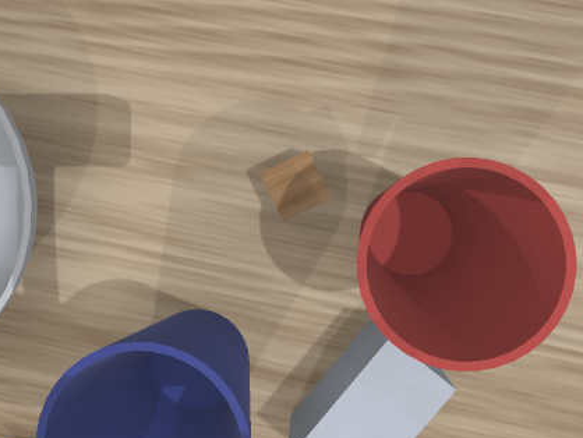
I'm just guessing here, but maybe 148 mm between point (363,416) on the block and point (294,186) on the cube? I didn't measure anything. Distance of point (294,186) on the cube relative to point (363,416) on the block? 101 mm
